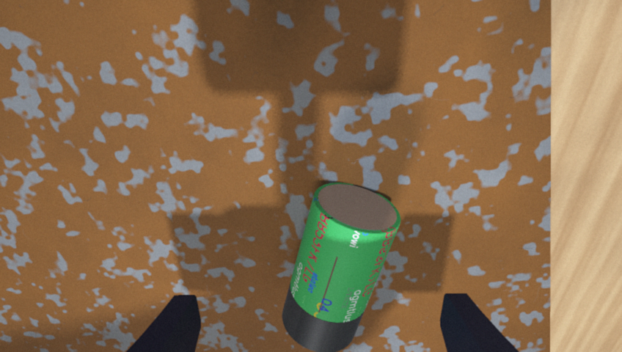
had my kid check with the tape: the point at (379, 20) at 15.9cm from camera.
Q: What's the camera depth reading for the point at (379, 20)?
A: 15.9cm
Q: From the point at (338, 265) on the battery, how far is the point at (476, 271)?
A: 9.8cm
